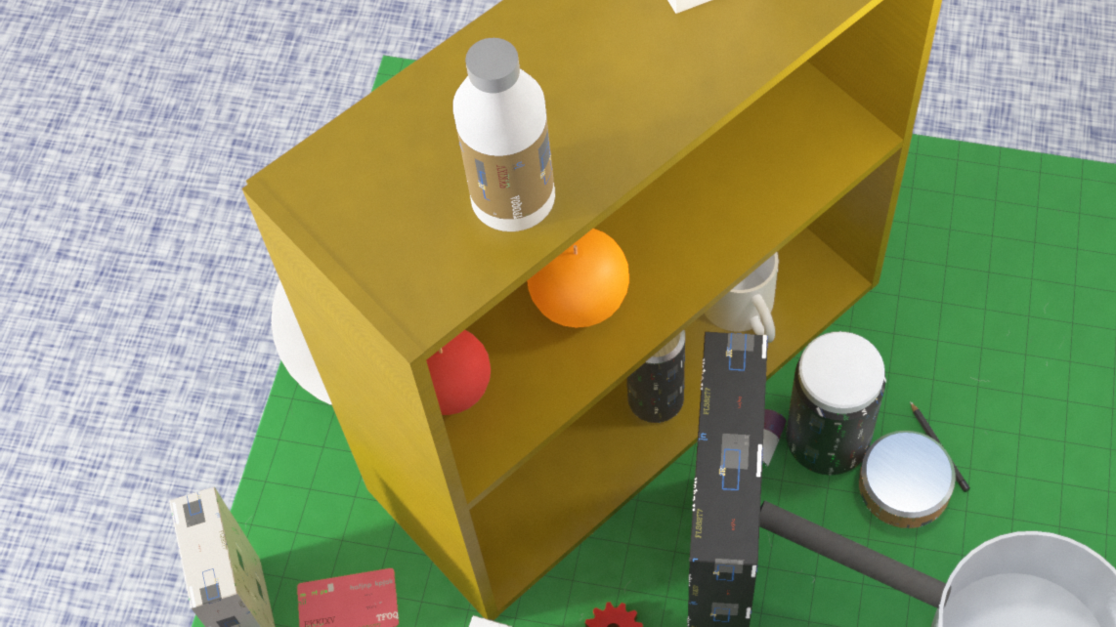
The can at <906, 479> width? Something like 0.08 meters.
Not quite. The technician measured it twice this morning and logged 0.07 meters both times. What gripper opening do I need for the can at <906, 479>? 0.07 meters
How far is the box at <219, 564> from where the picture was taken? 1.09 meters.
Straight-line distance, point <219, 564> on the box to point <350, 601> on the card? I get 0.16 meters.
